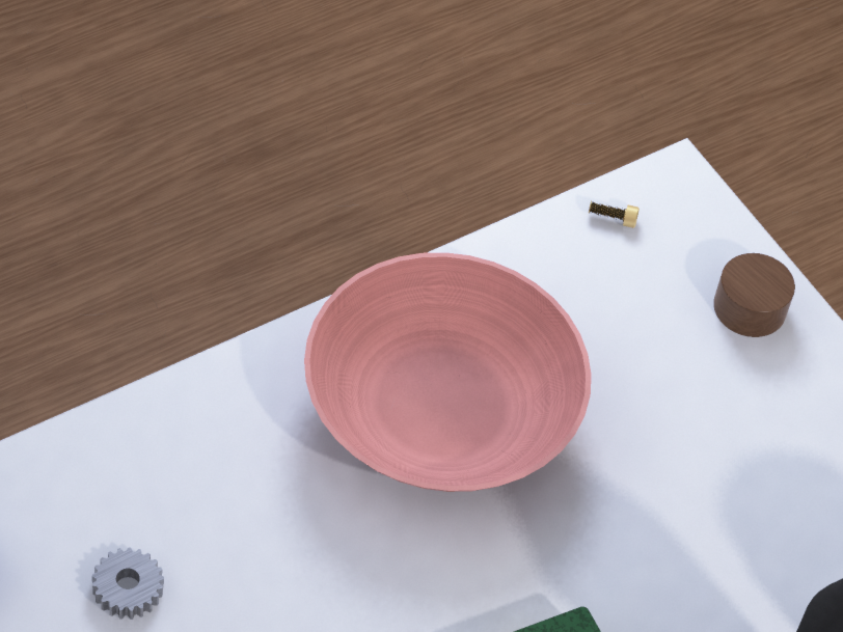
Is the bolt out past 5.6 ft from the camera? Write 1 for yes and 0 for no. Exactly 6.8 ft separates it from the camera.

1

